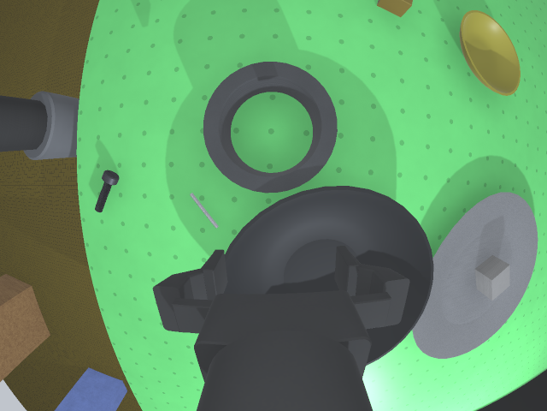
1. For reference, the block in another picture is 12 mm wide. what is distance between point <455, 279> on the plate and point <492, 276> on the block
Approx. 51 mm.
